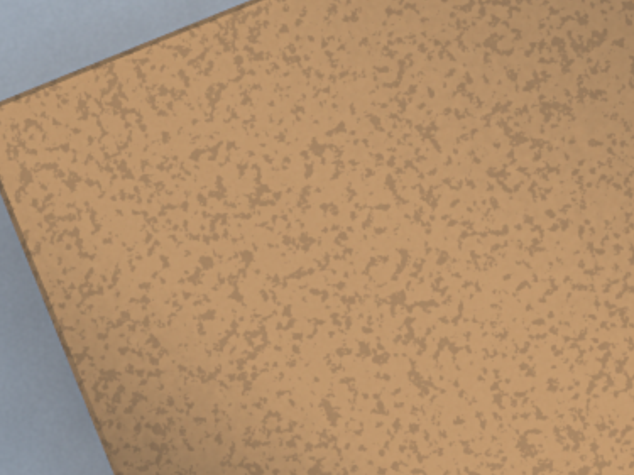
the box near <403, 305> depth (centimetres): 45.3
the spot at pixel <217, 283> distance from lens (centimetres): 45.3
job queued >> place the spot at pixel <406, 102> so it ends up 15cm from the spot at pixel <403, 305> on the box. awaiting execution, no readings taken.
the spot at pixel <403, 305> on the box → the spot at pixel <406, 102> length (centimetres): 2.7
